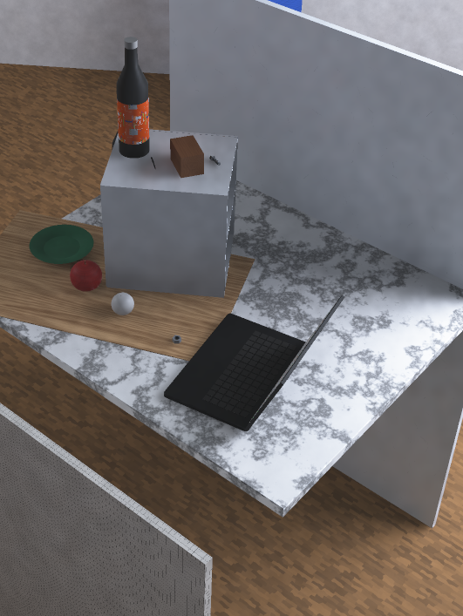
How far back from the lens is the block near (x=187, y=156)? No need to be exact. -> 2.4 m
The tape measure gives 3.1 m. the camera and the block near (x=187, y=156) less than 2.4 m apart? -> No
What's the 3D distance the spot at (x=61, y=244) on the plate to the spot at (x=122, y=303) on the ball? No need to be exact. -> 0.4 m
